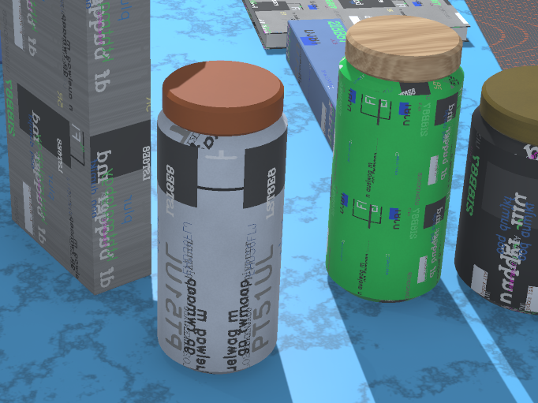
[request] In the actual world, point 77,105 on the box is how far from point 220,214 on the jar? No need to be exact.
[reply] about 11 cm
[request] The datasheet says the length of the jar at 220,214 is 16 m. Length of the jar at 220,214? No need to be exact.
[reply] I think there's been a mix-up: it looks like 16 cm, not 16 m.
